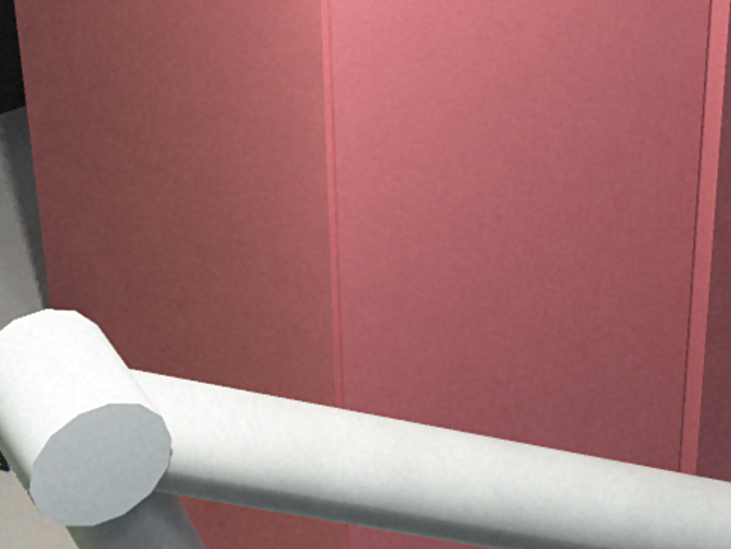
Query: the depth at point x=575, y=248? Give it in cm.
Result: 150 cm
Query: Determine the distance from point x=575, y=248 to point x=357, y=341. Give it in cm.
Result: 14 cm
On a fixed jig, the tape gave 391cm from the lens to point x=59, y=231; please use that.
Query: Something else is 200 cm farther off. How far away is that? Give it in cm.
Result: 591 cm
